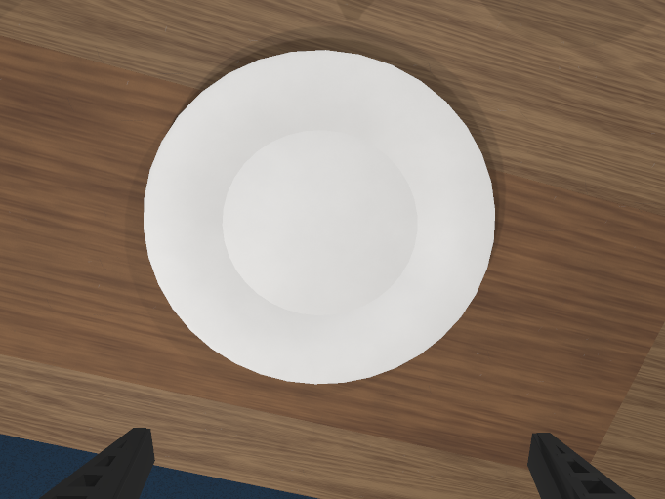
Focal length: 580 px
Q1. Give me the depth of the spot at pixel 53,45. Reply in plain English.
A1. The distance from the camera to the spot at pixel 53,45 is 0.371 meters.

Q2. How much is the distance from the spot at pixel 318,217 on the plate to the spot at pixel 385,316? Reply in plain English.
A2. The vector from the spot at pixel 318,217 on the plate to the spot at pixel 385,316 has a length of 0.091 meters.

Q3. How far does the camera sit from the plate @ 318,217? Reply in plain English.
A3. The scene depth at the plate @ 318,217 is 0.409 meters.

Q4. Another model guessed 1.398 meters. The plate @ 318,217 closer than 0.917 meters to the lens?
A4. yes

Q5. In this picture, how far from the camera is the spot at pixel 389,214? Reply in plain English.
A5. The depth of the spot at pixel 389,214 is 0.408 meters.

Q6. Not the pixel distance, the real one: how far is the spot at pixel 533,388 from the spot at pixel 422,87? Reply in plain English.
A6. Straight-line distance, the spot at pixel 533,388 to the spot at pixel 422,87: 0.26 meters.

